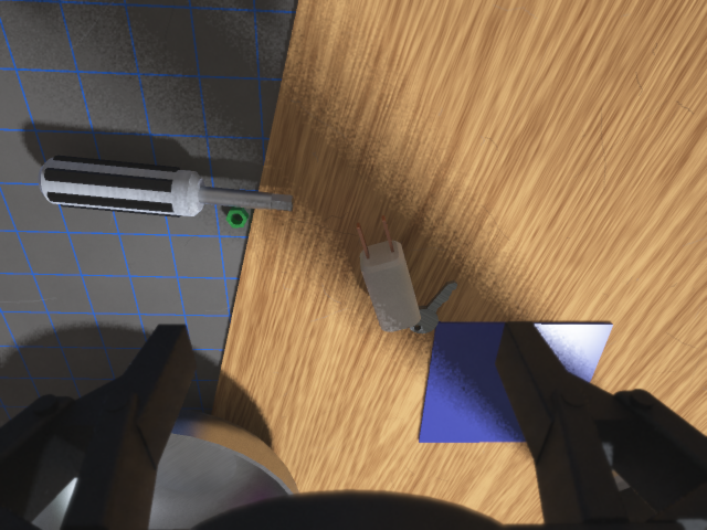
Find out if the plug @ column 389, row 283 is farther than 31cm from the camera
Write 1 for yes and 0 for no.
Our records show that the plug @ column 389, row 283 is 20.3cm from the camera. 0
